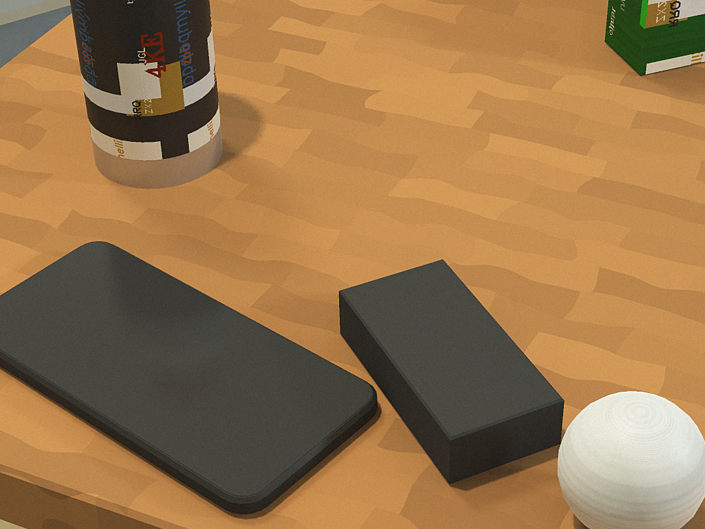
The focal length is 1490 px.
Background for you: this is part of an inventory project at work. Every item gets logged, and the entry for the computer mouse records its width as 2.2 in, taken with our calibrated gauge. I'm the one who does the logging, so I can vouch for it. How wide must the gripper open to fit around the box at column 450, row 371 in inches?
1.9 in
